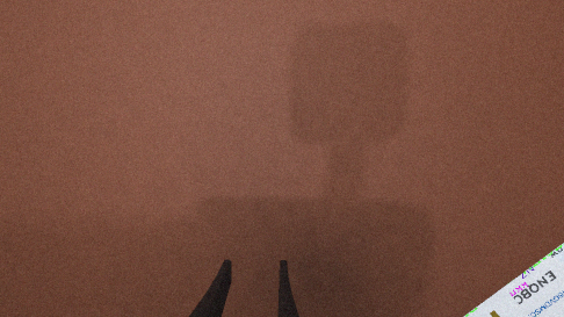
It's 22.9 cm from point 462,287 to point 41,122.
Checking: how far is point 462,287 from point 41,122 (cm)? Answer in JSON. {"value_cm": 22.9}
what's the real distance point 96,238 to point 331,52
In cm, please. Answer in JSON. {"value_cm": 15}
